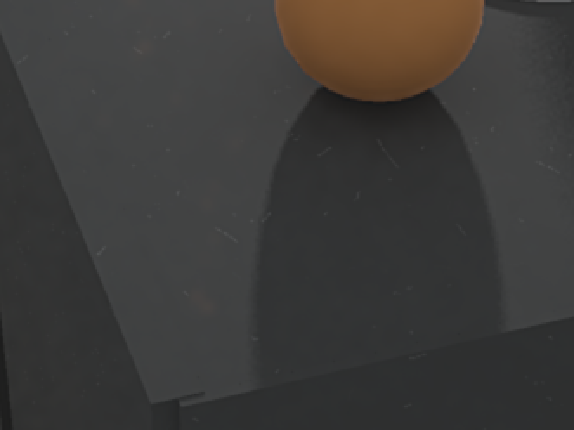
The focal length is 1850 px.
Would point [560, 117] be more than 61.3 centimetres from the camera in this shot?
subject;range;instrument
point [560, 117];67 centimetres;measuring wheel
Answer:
yes
